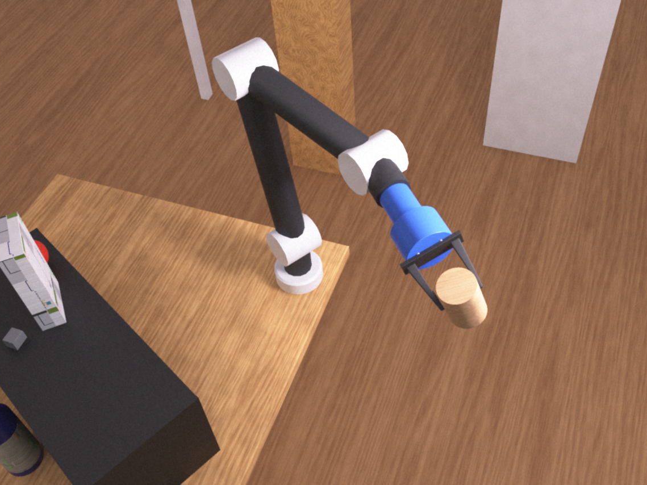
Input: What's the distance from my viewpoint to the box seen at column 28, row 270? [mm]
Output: around 1042 mm
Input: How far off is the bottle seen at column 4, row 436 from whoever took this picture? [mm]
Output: around 1089 mm
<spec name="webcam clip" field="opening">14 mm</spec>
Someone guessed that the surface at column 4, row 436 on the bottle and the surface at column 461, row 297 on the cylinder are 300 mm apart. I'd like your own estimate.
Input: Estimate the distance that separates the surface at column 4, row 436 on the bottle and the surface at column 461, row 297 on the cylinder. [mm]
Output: around 724 mm
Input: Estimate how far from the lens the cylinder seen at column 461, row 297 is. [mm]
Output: around 862 mm
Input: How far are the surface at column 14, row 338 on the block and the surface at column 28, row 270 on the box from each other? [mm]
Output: around 141 mm
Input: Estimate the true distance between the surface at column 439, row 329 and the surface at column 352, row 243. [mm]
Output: around 419 mm
